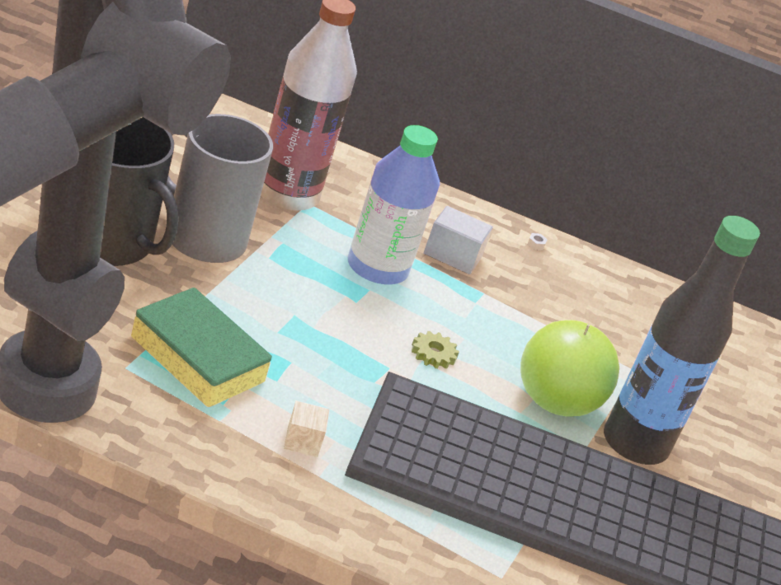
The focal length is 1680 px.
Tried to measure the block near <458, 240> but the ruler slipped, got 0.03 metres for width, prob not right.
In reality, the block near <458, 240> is 0.05 metres wide.
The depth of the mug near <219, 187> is 1.44 metres.
